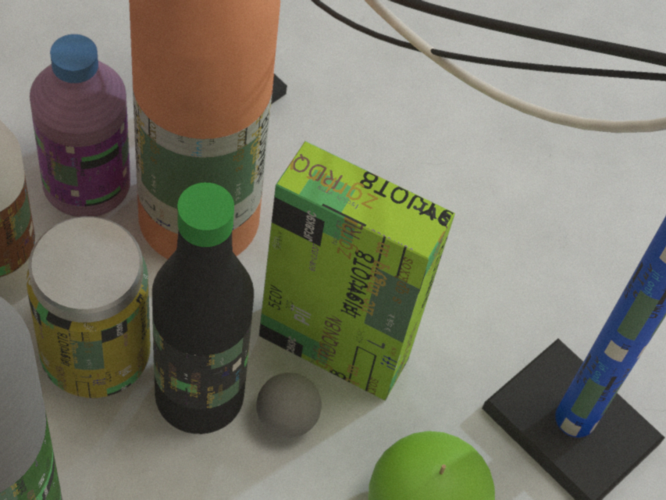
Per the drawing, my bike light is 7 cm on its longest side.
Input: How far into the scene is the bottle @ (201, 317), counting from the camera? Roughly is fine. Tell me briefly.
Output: 78 cm or so.
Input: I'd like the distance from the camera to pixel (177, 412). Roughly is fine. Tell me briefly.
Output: Roughly 89 cm from the viewpoint.
